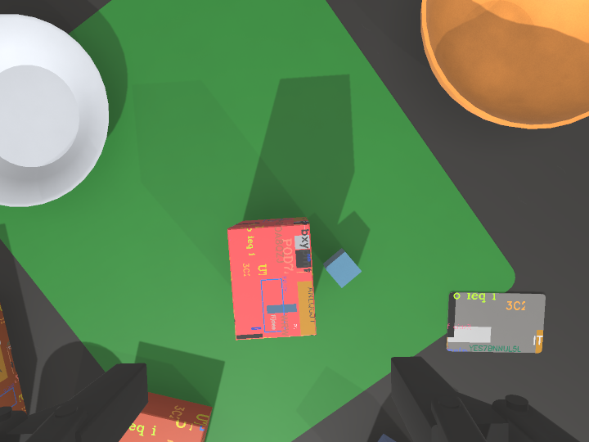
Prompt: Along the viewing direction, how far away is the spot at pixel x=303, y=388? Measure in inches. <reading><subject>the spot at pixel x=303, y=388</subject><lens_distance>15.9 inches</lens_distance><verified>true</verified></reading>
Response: 15.9 inches.

